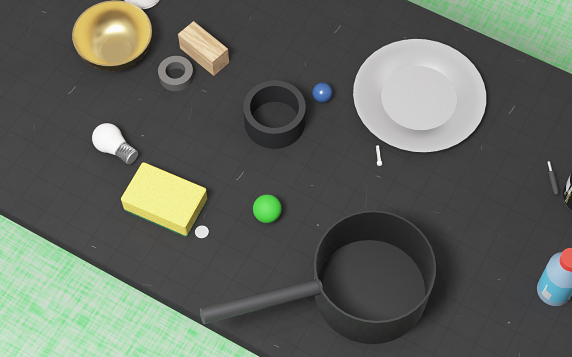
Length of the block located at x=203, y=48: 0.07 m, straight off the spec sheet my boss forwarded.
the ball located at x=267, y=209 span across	0.03 m
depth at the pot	1.31 m
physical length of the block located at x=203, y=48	0.07 m
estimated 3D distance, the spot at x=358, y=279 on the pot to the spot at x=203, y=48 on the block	0.36 m
